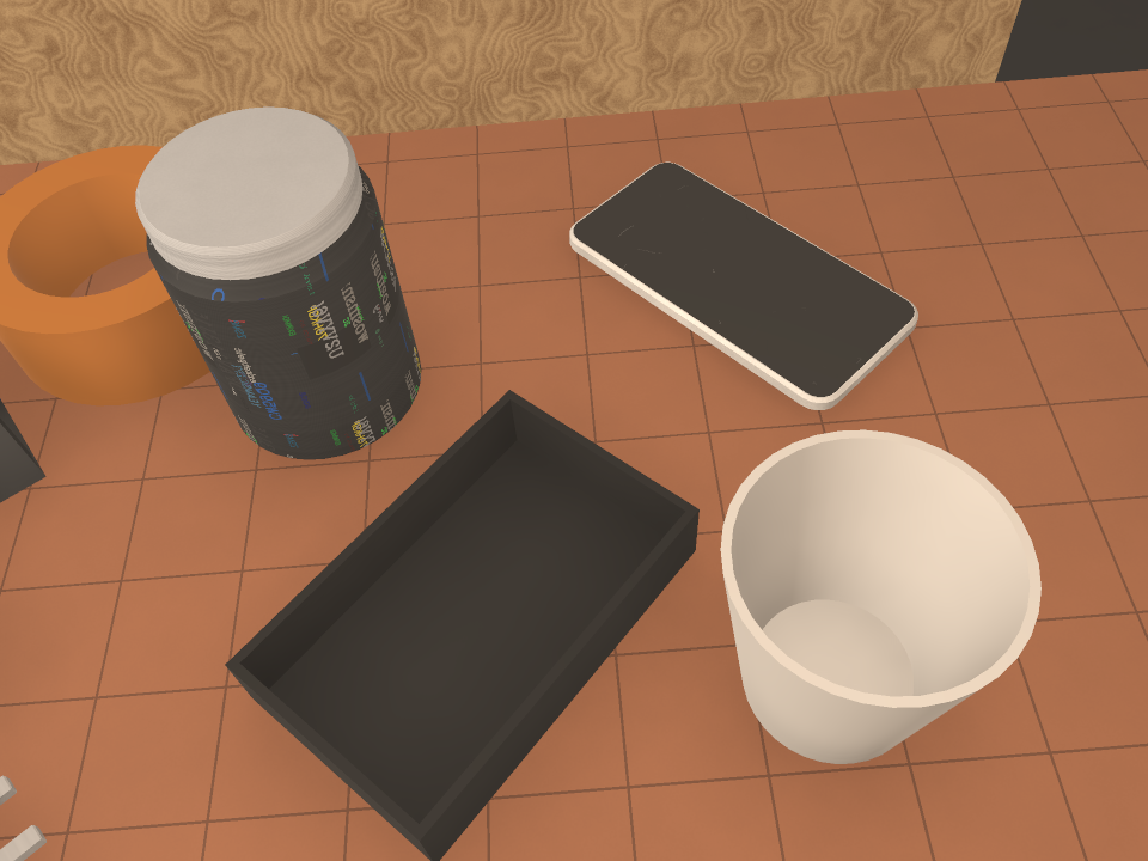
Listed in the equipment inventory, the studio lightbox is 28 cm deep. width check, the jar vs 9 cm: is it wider No
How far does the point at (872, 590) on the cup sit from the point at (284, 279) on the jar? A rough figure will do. 23 cm
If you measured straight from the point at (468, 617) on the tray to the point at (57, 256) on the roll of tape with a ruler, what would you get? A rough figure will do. 27 cm
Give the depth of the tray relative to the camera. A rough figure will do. 38 cm
